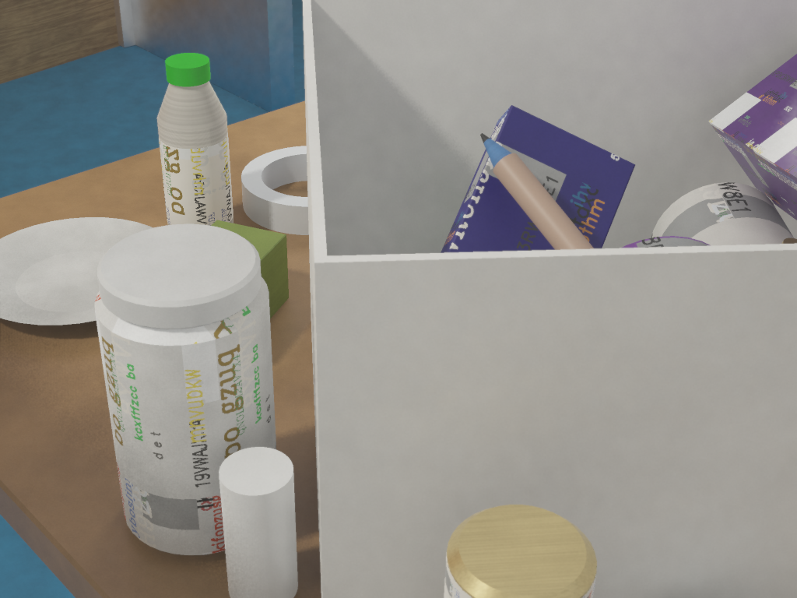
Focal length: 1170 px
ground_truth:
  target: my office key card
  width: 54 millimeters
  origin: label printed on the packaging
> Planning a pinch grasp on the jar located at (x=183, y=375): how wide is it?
Around 78 millimeters
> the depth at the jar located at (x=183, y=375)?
Around 525 millimeters
